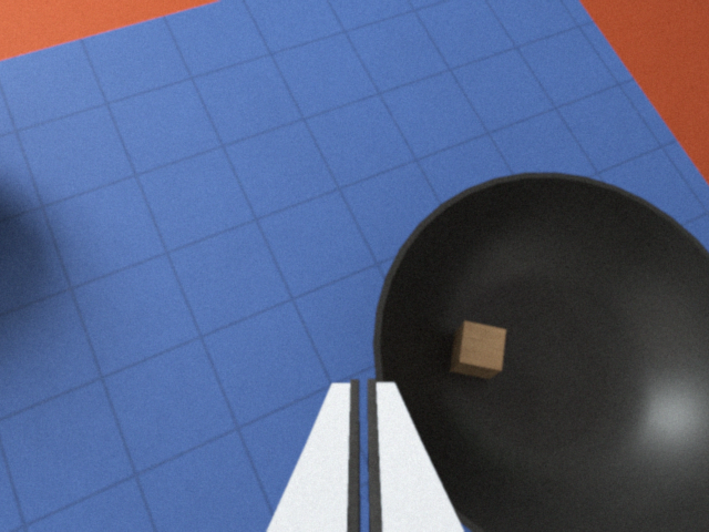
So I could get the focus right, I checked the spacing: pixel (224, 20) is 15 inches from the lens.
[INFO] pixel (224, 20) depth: 15 inches
